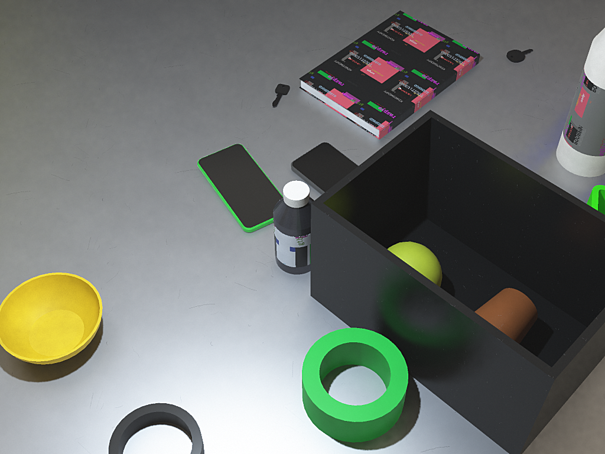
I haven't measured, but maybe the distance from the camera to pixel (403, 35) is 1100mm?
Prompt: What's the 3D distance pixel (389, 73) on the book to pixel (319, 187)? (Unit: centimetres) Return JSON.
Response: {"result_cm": 24.4}

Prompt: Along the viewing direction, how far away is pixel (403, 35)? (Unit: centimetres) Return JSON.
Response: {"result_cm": 128.7}

